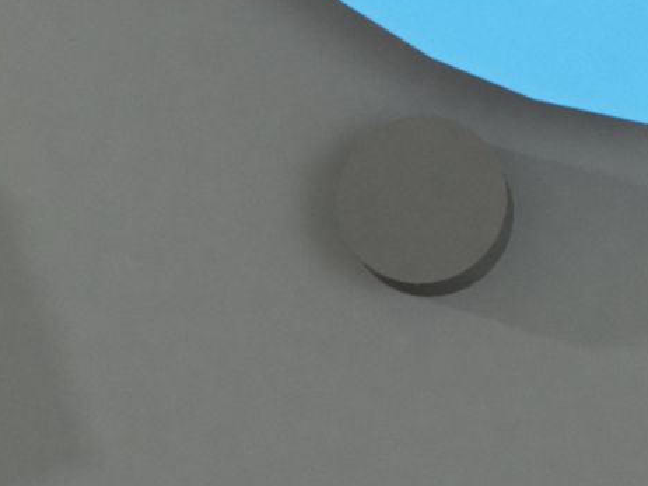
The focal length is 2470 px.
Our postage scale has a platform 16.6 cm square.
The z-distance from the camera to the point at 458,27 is 49.8 cm.
